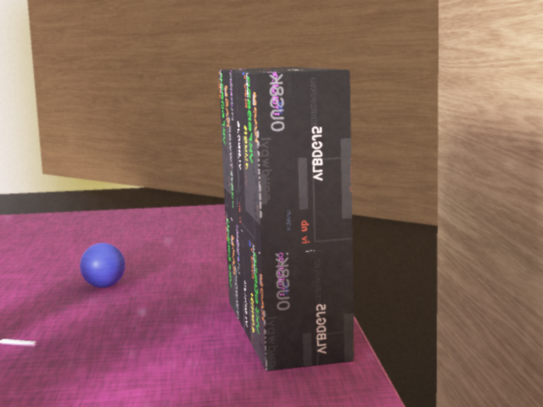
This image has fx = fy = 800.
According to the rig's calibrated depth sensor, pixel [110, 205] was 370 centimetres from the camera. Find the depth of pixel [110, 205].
370 centimetres
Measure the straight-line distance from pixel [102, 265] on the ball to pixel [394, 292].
174.5 centimetres
